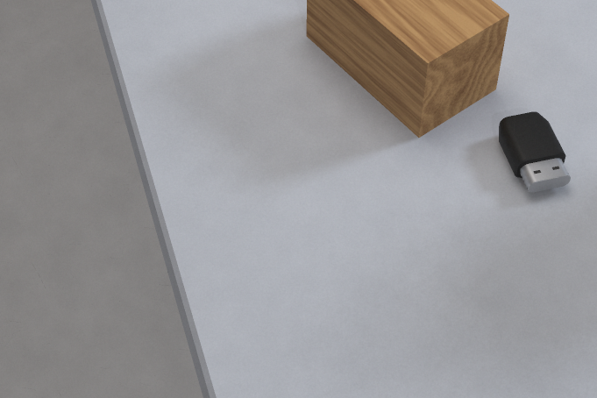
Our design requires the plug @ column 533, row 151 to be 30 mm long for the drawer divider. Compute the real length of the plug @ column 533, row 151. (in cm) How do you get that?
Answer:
Distance from the camera ≈ 53.3 cm
Endpoints: (516, 115), (551, 188)
Apparent size = √((551 − 516)² + (188 − 115)²) = 81 px
Focal length ≈ 1310 px
Real size = distance from the camera × apparent size / focal length = 53.3 × 81 / 1310 = 3.3 cm
